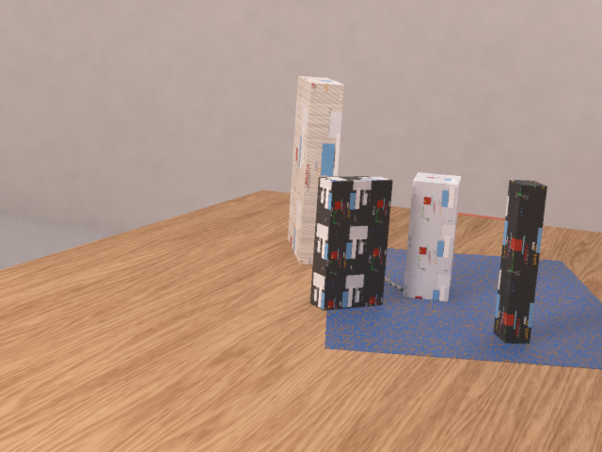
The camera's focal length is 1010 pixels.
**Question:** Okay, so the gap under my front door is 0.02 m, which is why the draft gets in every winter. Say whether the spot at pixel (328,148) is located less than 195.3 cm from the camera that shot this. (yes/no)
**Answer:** yes

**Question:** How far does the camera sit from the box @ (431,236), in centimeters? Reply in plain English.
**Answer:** The scene depth at the box @ (431,236) is 144.7 cm.

